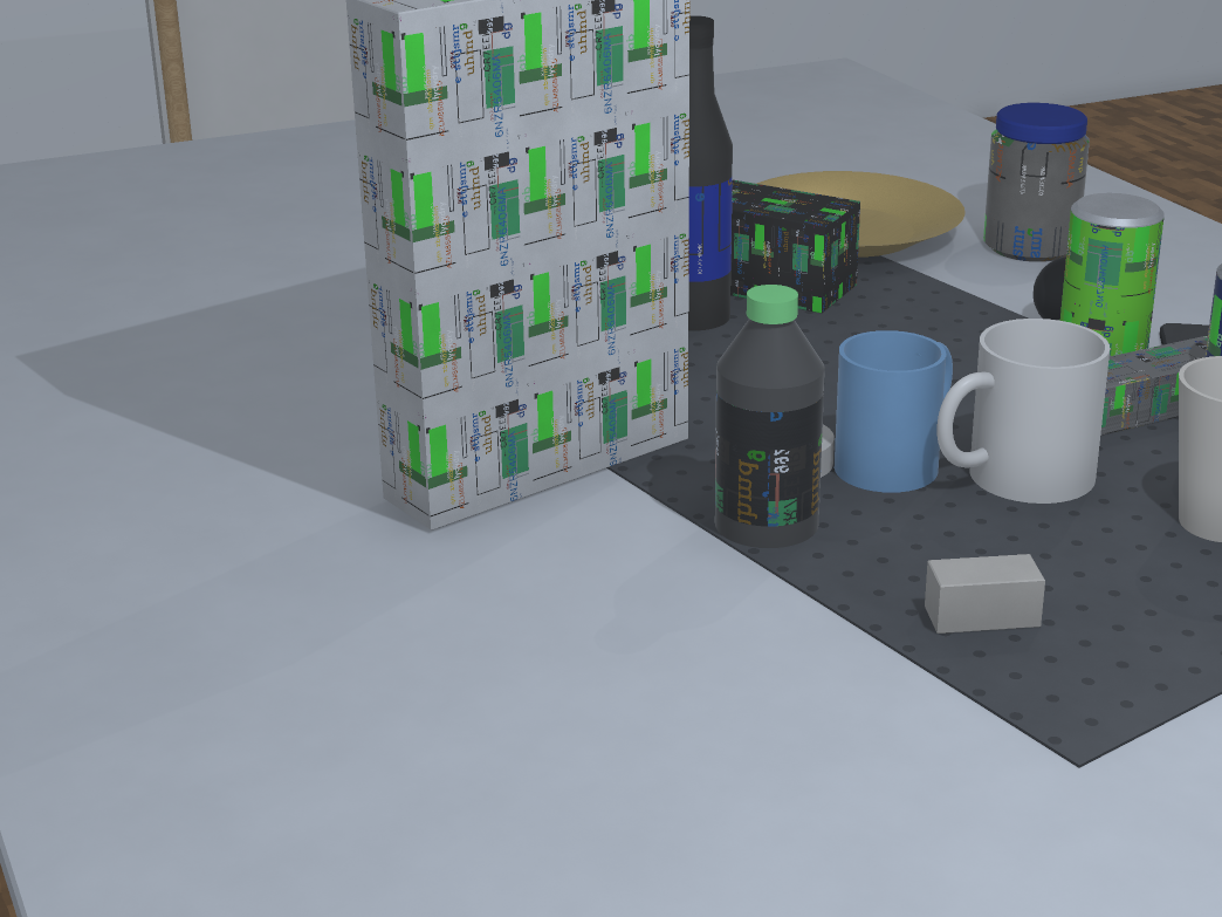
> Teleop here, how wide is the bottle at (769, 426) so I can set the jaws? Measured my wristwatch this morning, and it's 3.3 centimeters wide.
Just about 6.2 centimeters.
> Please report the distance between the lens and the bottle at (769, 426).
111.4 centimeters or so.
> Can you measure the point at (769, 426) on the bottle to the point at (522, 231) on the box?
approx 18.8 centimeters
